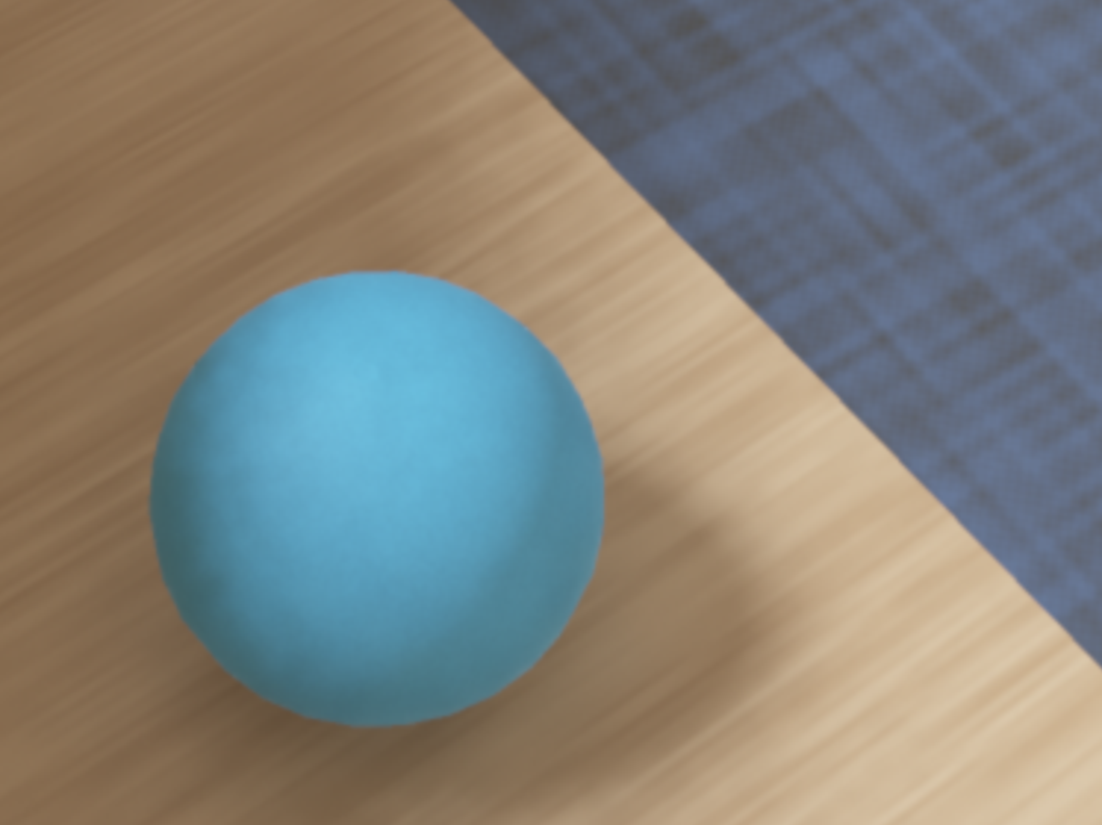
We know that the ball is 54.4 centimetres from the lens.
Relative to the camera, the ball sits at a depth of 54.4 centimetres.
